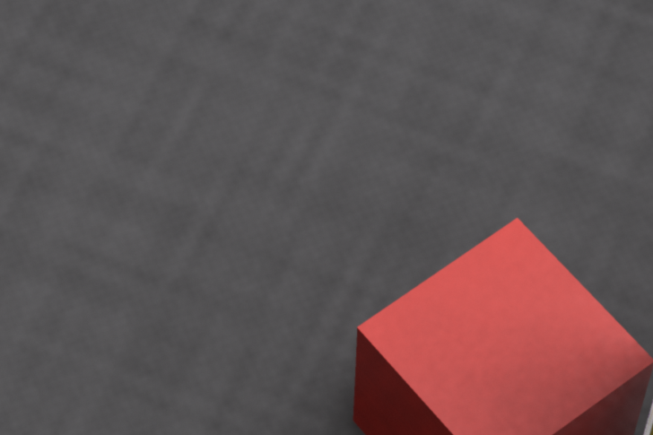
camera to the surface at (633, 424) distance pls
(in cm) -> 45 cm
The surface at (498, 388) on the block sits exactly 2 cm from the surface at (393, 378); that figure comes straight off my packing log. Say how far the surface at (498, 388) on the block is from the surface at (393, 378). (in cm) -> 2 cm
